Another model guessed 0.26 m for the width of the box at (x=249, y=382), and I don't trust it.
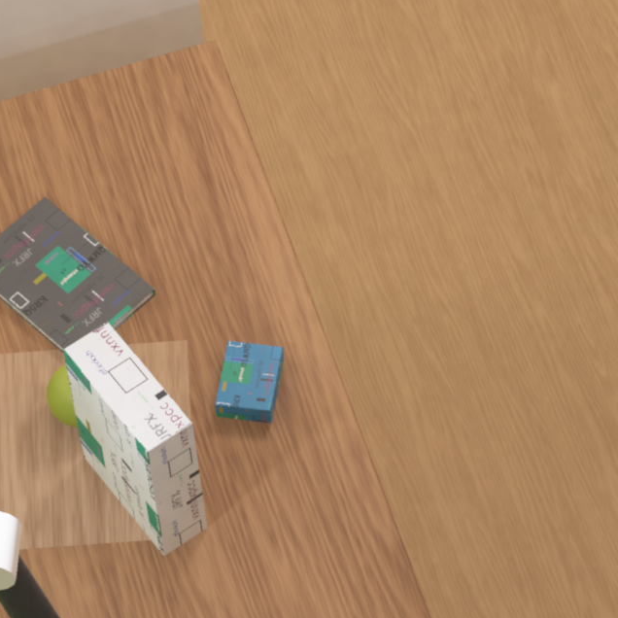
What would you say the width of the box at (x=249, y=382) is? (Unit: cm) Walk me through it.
Depth ≈ 430.2 cm
Edge pixels: (220, 376), (277, 387)
Size in the image = sqrt((277 - 220)^2 + (387 - 376)^2) = 58 px
Focal length ≈ 3830 px
Physical size = depth * size in the image / focal length = 430.2 * 58 / 3830 = 6.5 cm
